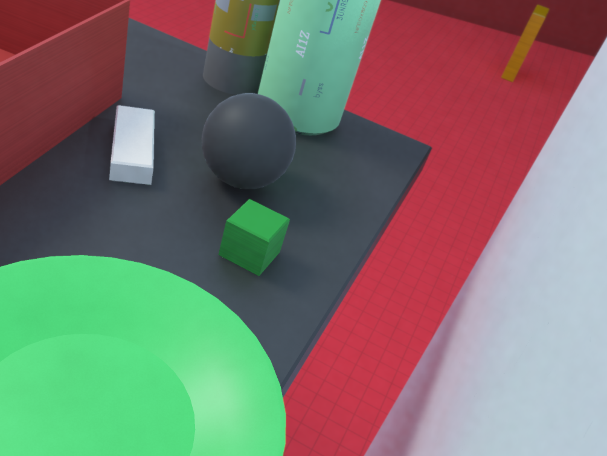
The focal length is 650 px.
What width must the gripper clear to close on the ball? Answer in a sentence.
The span of the ball from edge to edge is 6.8 centimetres.
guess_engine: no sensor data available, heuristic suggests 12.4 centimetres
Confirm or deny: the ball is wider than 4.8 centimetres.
Yes.
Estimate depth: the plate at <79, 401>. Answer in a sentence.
Seen from the camera, the plate at <79, 401> lies at a depth of 32.7 centimetres.
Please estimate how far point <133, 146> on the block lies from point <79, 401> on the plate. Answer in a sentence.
A straight line from point <133, 146> on the block to point <79, 401> on the plate would be 22.3 centimetres long.
